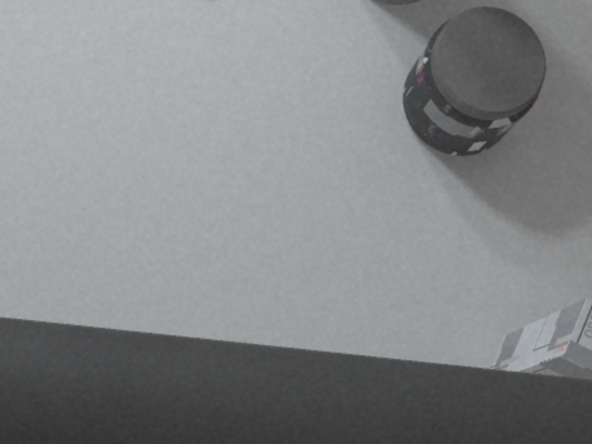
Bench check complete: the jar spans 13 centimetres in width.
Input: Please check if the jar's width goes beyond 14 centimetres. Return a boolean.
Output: False
